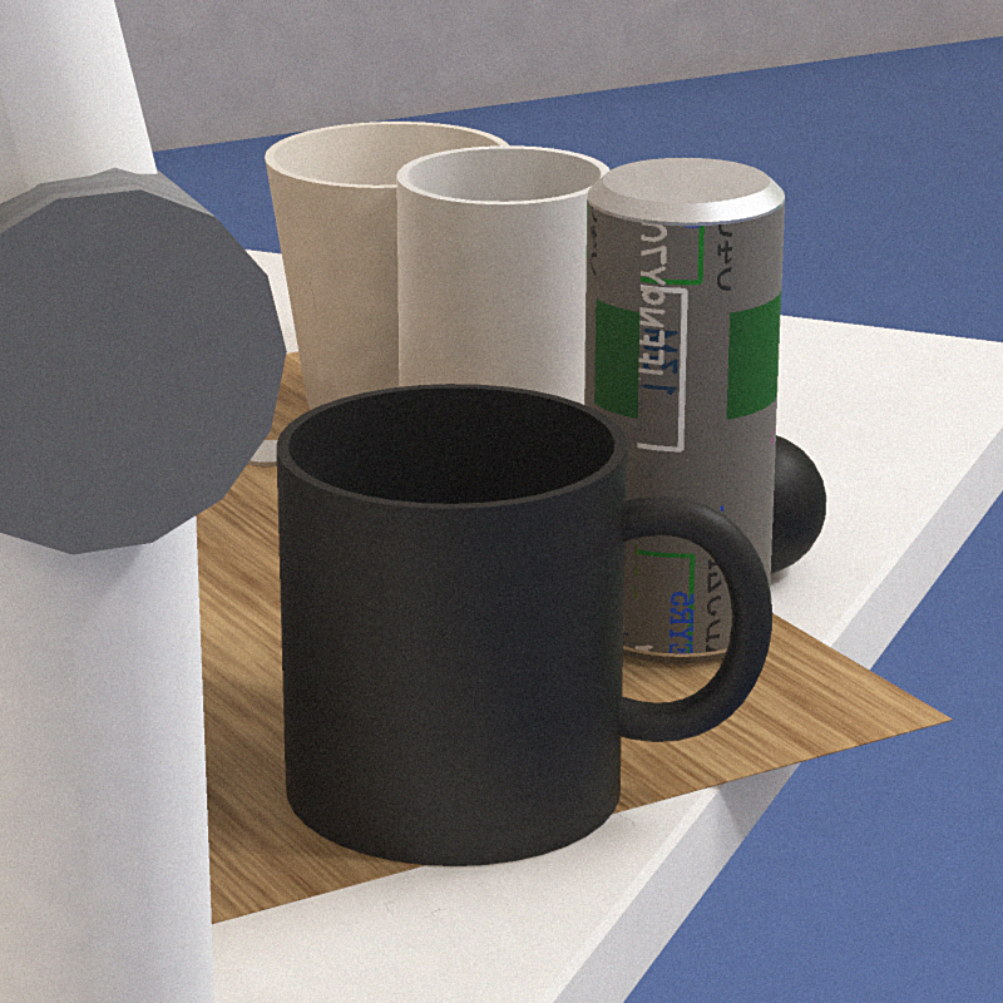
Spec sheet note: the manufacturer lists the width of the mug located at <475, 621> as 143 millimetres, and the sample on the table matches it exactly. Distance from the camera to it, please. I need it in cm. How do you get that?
Physical size = 14.3 cm (from the question)
Edges: (281, 629), (771, 616)
Apparent size = √((771 − 281)² + (629 − 616)²) = 490 px
Focal length ≈ 3020 px
Distance = focal length × physical size ÷ apparent size = 3020 × 14.3 ÷ 490 = 88.1 cm
